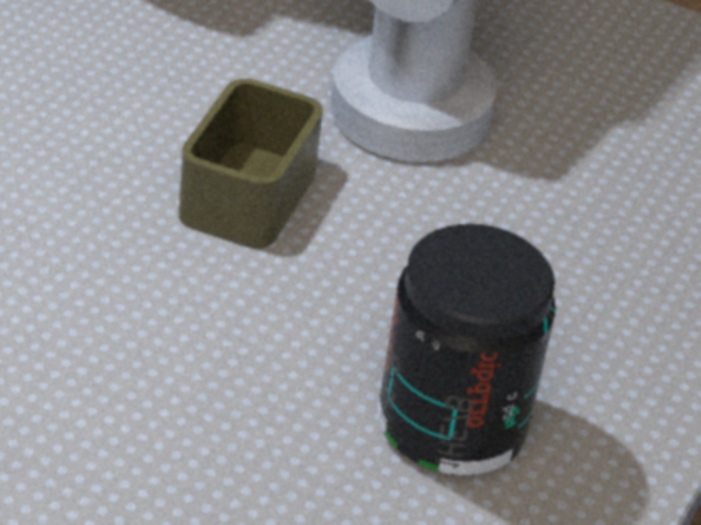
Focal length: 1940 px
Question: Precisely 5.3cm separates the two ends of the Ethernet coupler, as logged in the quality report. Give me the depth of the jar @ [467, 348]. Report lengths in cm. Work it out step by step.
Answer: Actual span ≈ 13.9 cm
Edges: (442, 470), (491, 225)
Apparent span = √((491 - 442)² + (470 - 225)²) = 250 px
Depth = focal length · actual span / apparent span = 1940 · 13.9 / 250 = 107.9 cm
